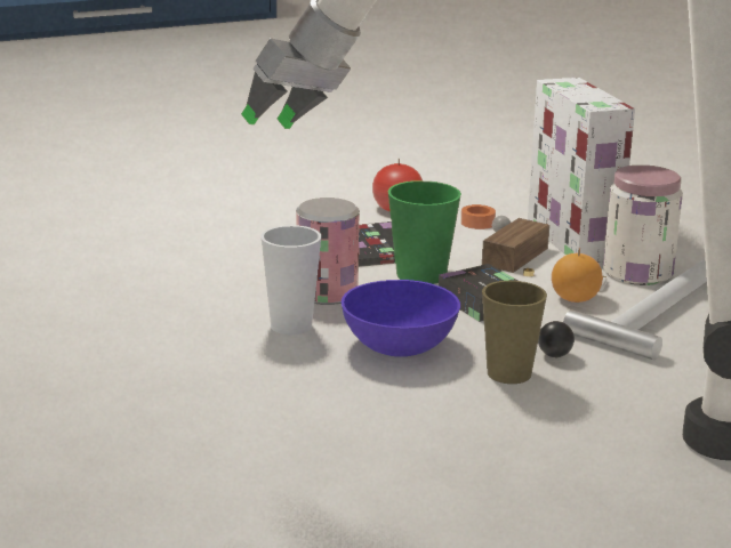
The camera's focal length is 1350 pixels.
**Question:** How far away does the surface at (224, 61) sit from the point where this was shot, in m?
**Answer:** around 2.65 m

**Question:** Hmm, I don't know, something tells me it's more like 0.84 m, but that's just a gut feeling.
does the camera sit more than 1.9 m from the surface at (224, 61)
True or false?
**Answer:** true

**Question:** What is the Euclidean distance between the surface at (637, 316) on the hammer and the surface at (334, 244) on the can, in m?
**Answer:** around 0.35 m

